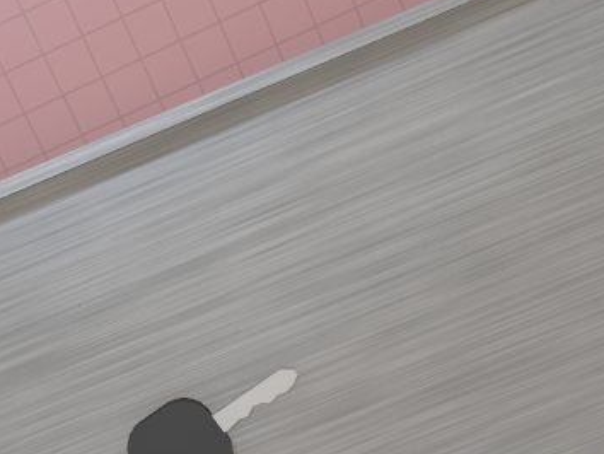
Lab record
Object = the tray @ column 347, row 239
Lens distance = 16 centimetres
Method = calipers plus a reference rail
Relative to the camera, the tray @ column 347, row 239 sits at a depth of 16 centimetres.
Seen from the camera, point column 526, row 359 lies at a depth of 17 centimetres.
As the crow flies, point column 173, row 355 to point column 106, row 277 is 2 centimetres.
